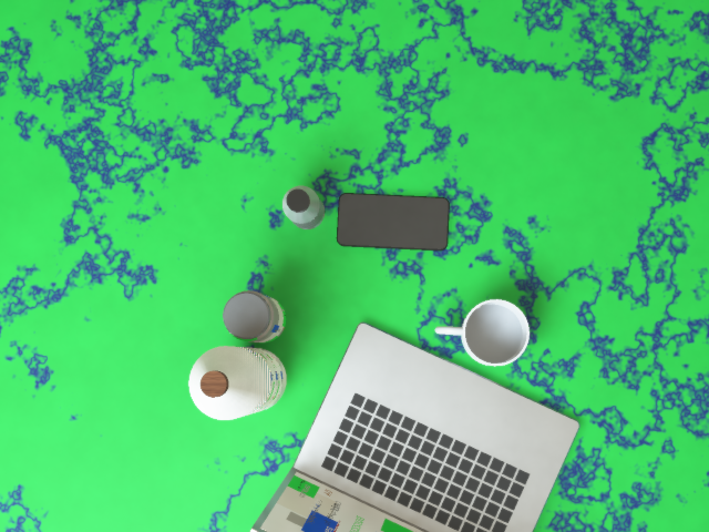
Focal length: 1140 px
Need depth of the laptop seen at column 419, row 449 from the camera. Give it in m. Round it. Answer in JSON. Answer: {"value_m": 1.6}
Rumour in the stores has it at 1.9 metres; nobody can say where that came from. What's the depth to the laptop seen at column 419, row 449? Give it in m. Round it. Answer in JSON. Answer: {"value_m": 1.6}
